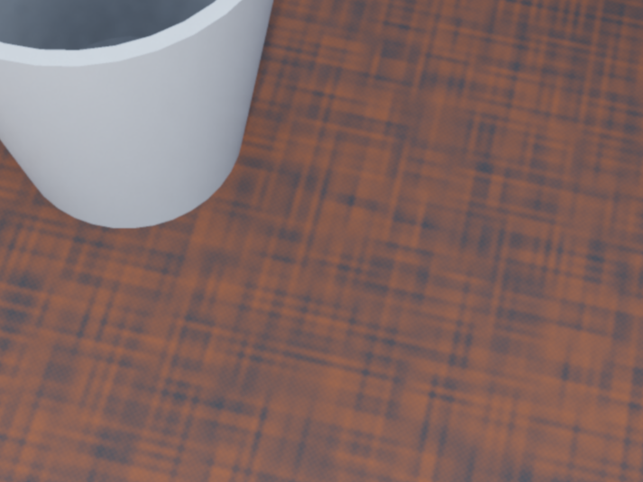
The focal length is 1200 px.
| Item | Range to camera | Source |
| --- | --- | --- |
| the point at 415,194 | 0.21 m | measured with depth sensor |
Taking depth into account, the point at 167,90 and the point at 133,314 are 0.053 m apart.
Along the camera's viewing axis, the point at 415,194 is 0.21 m out.
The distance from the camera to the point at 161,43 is 0.147 m.
